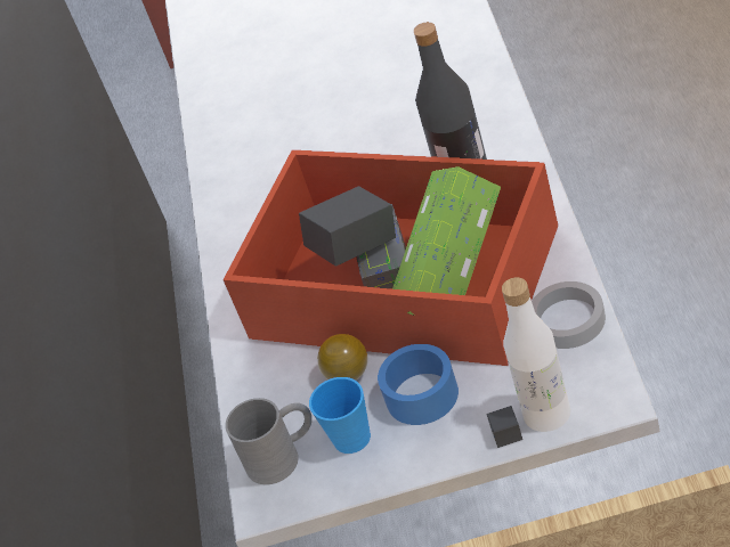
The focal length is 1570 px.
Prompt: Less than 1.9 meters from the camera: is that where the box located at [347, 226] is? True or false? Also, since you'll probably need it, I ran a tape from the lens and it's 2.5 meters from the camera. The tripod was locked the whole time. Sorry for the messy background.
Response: false

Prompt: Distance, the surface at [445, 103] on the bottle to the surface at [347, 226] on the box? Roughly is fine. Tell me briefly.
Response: I get 0.3 meters.

